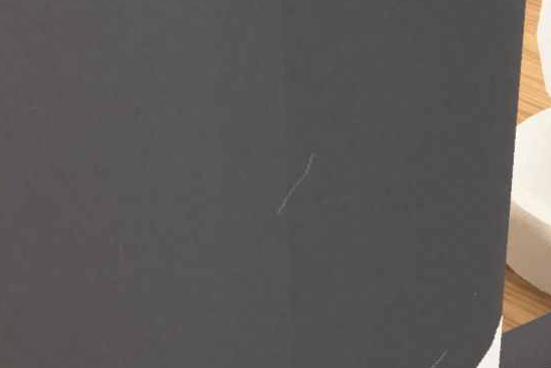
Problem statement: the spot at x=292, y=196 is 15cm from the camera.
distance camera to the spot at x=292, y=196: 15cm
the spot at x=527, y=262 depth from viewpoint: 48cm
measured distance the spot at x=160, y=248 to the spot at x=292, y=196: 1.6cm
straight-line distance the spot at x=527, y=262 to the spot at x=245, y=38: 35.5cm
